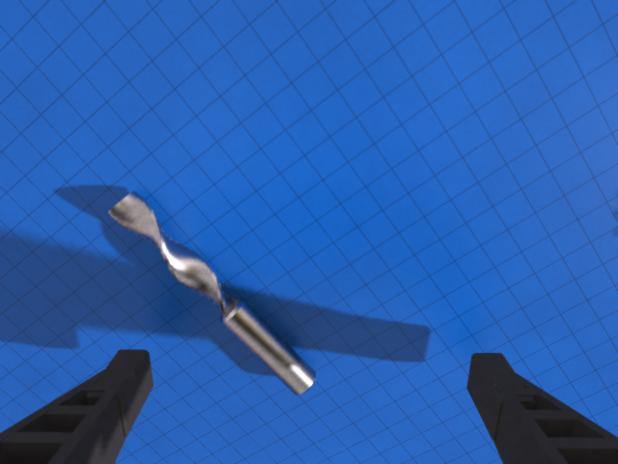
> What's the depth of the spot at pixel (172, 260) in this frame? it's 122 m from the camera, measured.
Roughly 122 mm. The 122 m figure must have the wrong number or unit.
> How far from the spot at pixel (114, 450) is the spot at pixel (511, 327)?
Approximately 118 mm.
